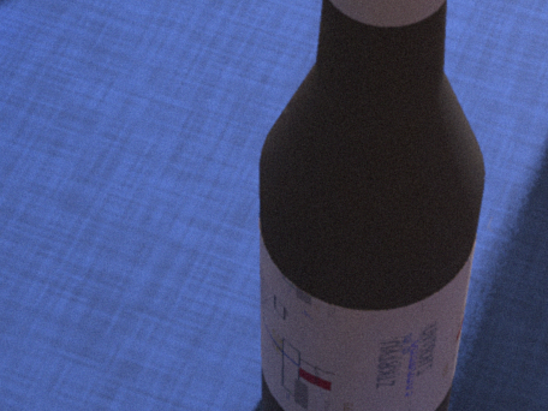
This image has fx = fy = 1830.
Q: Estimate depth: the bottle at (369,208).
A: Depth: 45.7 cm.
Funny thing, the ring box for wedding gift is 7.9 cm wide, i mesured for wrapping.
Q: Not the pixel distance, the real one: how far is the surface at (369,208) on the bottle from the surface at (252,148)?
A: approx 20.5 cm
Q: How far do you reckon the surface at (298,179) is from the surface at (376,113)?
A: Approximately 3.5 cm.
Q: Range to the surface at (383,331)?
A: Approximately 49.5 cm.
